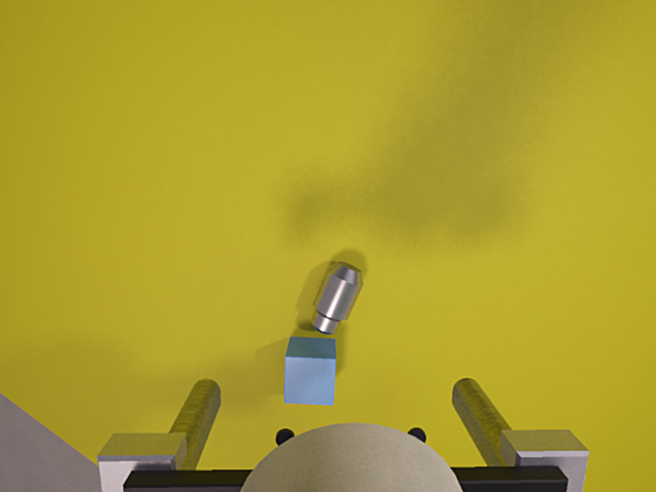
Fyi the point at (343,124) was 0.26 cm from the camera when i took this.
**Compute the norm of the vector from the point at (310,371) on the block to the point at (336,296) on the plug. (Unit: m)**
around 0.05 m

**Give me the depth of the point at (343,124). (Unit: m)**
I think there's been a mix-up: it looks like 0.255 m, not 0.26 cm.

